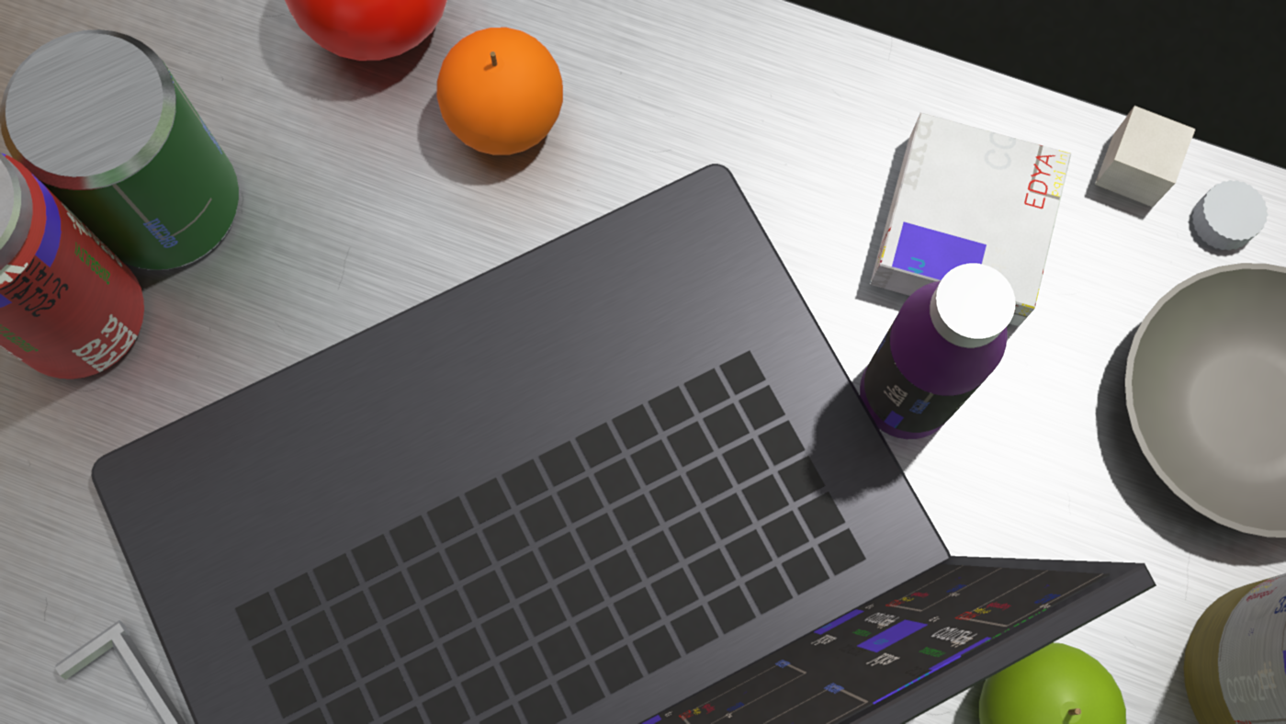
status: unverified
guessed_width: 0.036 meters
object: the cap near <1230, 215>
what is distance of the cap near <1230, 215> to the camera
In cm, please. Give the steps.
Physical size ≈ 3.5 cm
Edges: (1204, 241), (1256, 189)
Apparent size = √((1256 − 1204)² + (241 − 189)²) = 74 px
Focal length ≈ 1440 px
Depth = focal length × physical size ÷ apparent size = 1440 × 3.5 ÷ 74 = 68.1 cm
